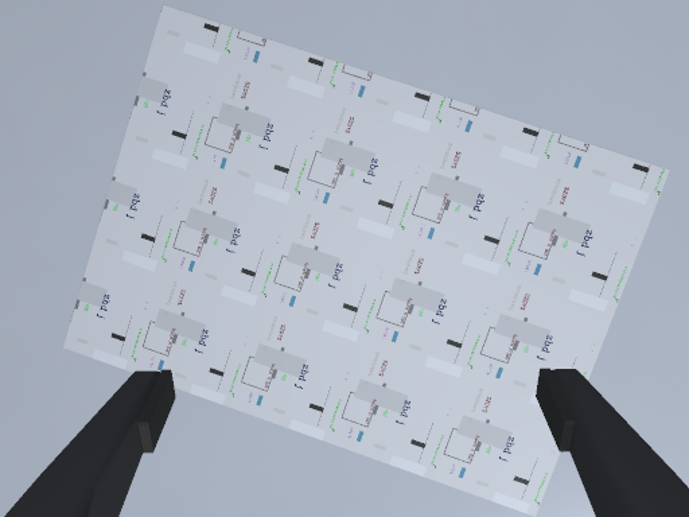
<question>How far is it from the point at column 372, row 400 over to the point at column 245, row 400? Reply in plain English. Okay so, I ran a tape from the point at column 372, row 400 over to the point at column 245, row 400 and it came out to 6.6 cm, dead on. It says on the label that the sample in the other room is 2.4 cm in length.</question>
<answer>No need to estimate: it's 6.6 cm.</answer>
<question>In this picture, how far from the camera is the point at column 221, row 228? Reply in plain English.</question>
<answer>31.4 cm.</answer>
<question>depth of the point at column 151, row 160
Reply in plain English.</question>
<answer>31.4 cm from the camera.</answer>
